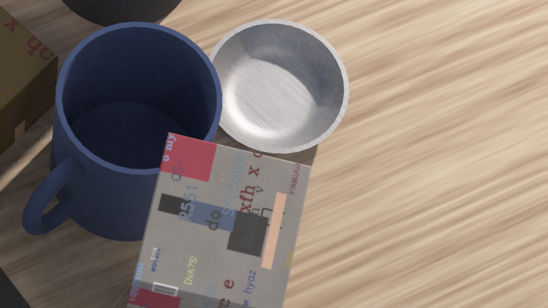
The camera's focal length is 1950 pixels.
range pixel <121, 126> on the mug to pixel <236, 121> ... 67 mm
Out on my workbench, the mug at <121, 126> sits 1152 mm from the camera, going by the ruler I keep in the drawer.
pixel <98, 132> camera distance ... 1149 mm
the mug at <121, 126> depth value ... 1152 mm
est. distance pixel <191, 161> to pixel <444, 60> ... 330 mm
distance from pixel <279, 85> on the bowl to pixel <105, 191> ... 161 mm
